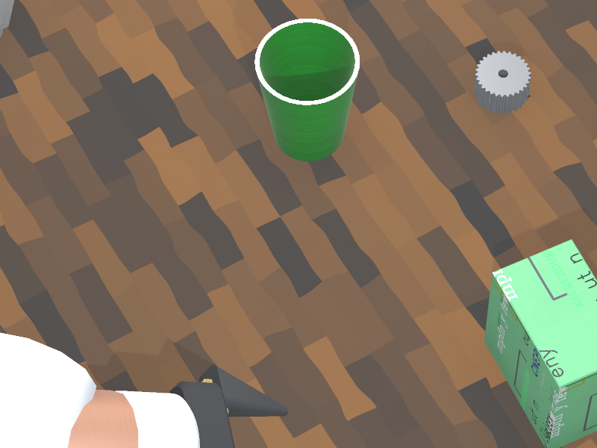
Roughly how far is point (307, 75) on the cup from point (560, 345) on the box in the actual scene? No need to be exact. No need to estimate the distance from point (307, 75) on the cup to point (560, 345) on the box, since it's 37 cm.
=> 37 cm.
